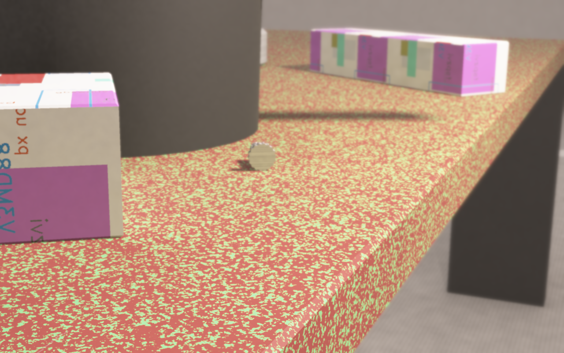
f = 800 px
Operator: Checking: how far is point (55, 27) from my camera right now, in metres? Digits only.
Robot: 0.345
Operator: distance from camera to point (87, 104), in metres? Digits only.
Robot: 0.24
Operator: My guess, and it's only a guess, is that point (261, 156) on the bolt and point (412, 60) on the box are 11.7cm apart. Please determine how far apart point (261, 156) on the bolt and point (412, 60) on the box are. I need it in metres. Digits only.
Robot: 0.3
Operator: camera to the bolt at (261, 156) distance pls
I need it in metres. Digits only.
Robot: 0.34
